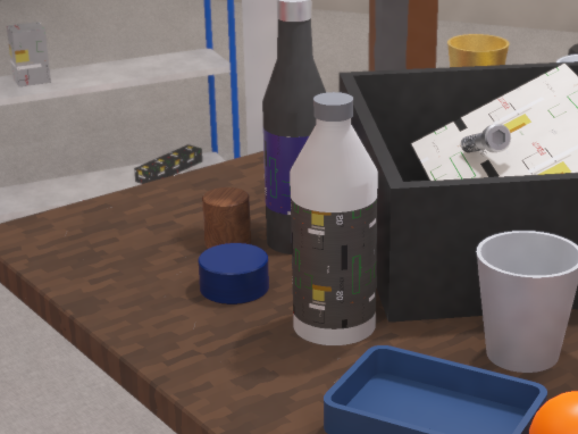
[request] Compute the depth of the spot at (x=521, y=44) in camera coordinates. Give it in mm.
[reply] 4153 millimetres
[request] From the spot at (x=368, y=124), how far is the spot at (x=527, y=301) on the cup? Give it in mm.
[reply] 267 millimetres
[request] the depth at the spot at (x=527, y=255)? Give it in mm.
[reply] 977 millimetres
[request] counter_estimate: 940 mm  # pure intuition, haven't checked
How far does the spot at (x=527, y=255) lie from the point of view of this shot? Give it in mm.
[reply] 977 millimetres
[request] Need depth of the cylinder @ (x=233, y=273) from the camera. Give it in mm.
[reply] 1048 millimetres
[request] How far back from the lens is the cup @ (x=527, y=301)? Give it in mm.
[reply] 913 millimetres
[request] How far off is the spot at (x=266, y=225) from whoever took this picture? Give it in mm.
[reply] 1165 millimetres
